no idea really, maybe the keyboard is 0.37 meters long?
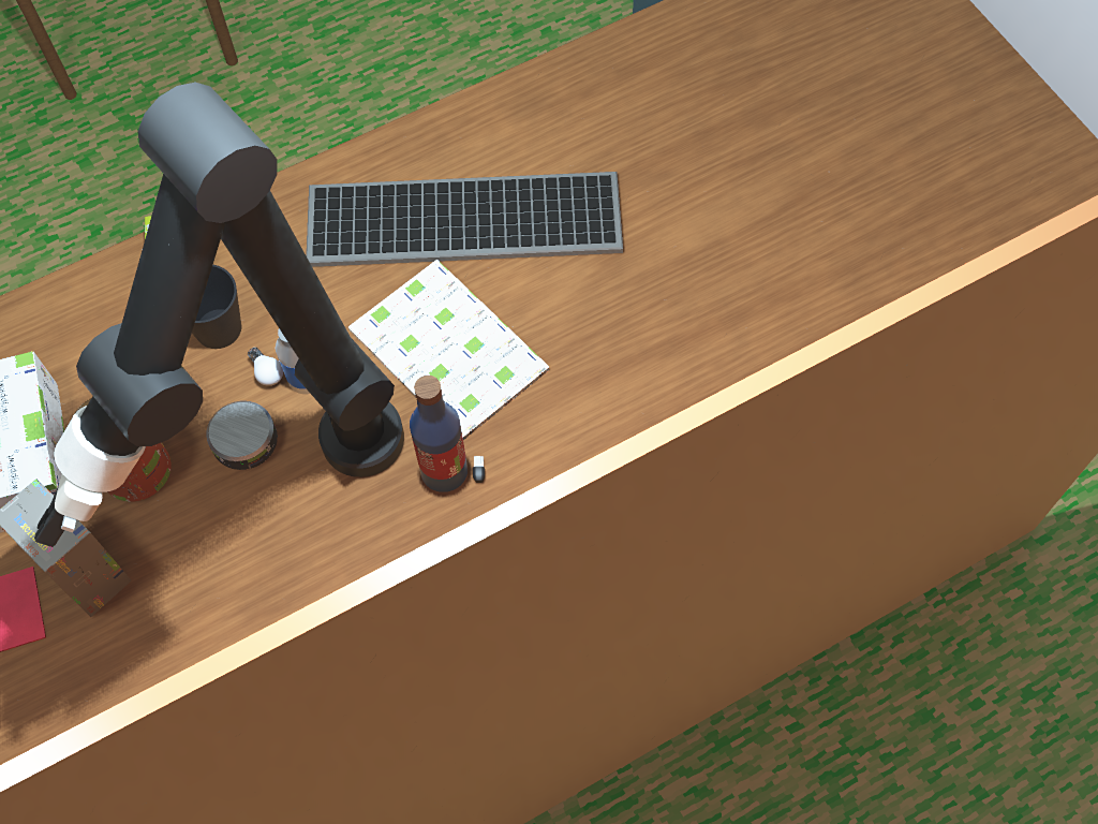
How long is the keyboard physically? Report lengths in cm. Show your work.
Depth ≈ 189.0 cm
Endpoints: (308, 226), (619, 212)
Apparent size = √((619 − 308)² + (226 − 212)²) = 311 px
Focal length ≈ 1370 px
True size = depth × apparent size / focal length = 189.0 × 311 / 1370 = 42.9 cm
